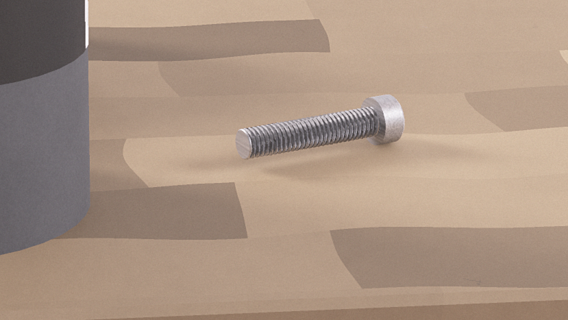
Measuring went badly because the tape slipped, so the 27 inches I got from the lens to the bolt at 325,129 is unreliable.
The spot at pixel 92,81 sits 25.6 inches from the camera.
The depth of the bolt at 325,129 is 23.3 inches.
